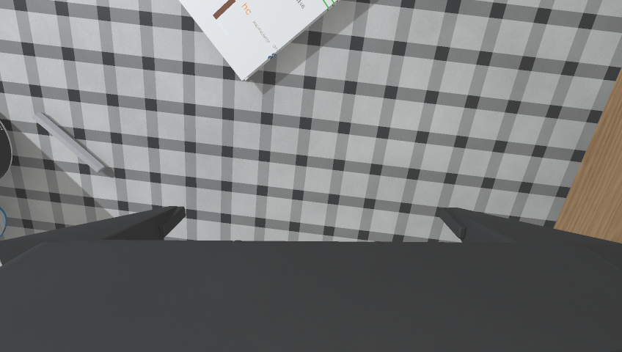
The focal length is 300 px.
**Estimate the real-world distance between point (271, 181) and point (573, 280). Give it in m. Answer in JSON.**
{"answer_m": 0.173}

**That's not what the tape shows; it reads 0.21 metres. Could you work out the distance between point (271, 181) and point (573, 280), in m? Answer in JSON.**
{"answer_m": 0.21}

